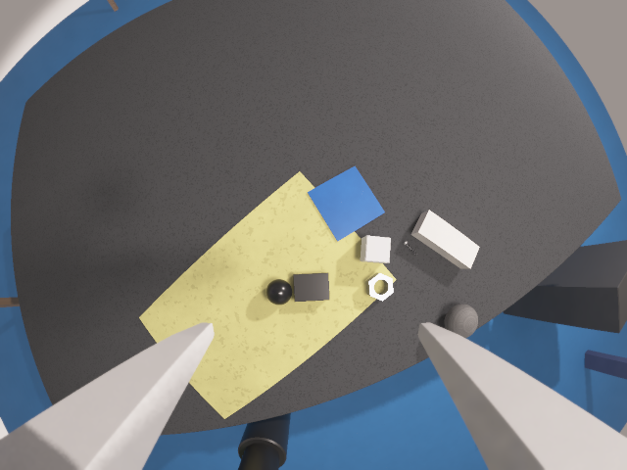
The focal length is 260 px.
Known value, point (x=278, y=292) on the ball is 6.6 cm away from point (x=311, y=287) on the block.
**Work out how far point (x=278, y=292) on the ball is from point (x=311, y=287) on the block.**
I'll go with the given 6.6 cm.

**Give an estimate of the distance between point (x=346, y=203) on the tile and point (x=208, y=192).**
Straight line: 31.2 cm.

